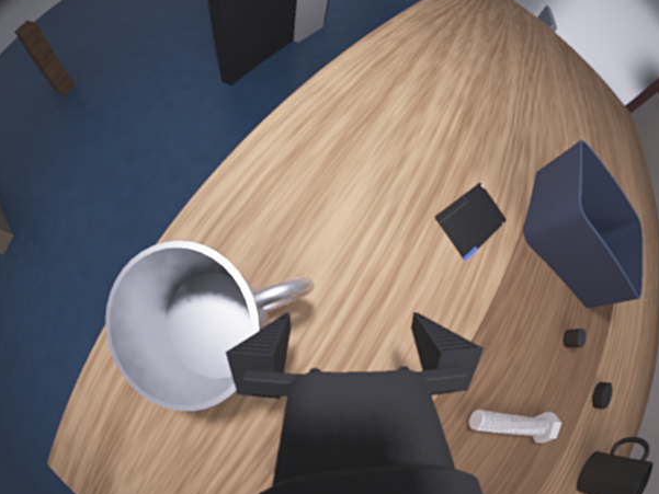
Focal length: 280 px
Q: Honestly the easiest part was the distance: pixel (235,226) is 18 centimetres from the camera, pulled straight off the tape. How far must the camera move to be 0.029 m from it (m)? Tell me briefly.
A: That comes to 0.151 m.
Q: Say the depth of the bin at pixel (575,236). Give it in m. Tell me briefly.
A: That's 0.164 m.
